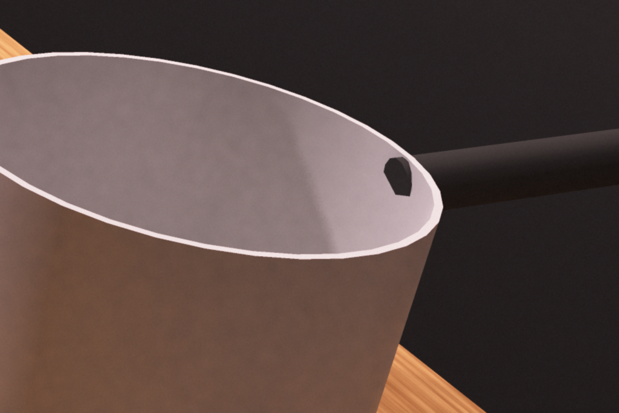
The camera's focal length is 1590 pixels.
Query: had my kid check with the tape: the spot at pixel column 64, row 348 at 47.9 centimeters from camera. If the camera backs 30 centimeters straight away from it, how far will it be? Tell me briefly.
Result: Going by the figure you gave, it's 77.9 centimeters.
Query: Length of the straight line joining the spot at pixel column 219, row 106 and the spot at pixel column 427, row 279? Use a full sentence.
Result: The segment joining the spot at pixel column 219, row 106 and the spot at pixel column 427, row 279 has a length of 51 centimeters.
